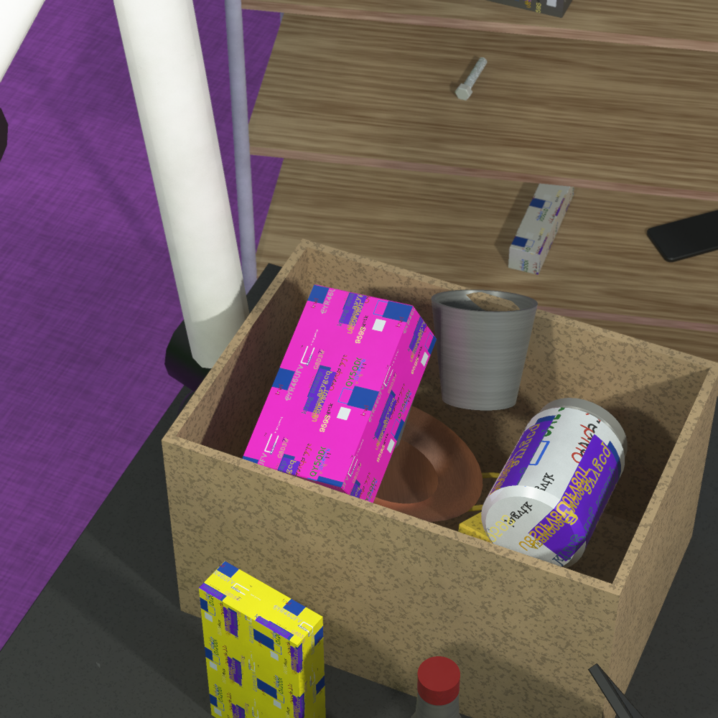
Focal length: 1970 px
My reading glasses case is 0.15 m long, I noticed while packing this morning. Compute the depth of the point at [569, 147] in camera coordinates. Maybe 2.55 m.
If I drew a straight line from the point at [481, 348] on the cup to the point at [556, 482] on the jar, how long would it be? Around 0.14 m, point to point.
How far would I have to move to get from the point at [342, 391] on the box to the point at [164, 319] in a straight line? Roughly 1.48 m.
